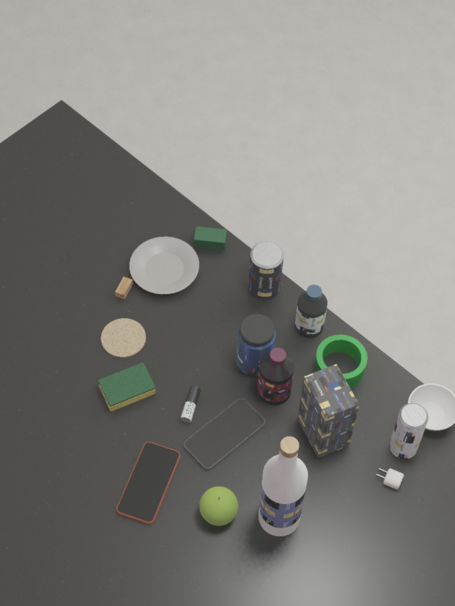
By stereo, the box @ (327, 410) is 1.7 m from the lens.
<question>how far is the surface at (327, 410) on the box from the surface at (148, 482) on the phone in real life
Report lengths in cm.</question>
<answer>It comes to 31 cm.</answer>
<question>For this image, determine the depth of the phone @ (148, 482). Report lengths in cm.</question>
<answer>178 cm.</answer>
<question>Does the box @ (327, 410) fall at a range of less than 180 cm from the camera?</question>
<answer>Yes</answer>
